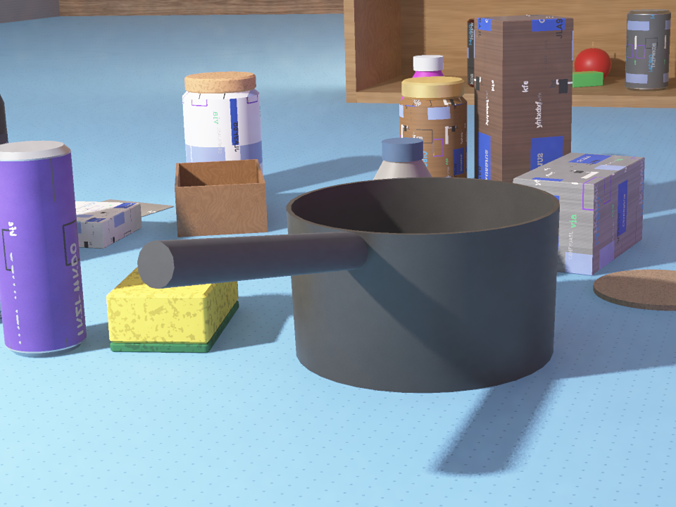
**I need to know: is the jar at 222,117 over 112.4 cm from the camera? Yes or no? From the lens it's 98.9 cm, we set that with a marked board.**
No.

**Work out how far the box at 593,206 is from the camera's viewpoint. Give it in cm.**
That's 74.3 cm.

